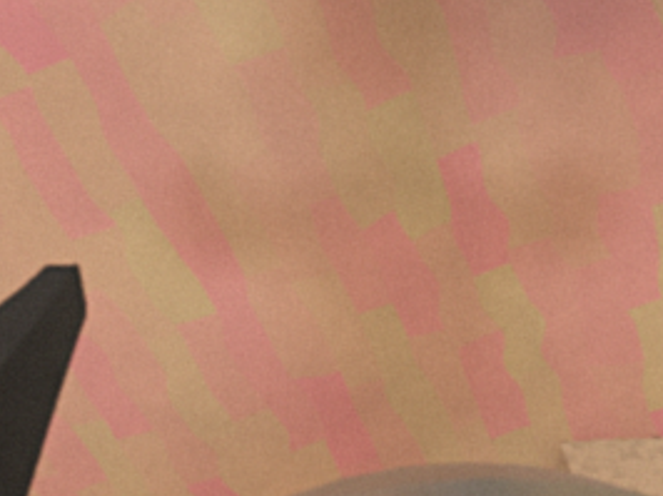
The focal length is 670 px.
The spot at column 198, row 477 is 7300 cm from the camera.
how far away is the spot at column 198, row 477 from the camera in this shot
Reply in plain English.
It looks closer to 26.1 cm, so I'd double-check that 7300 cm.

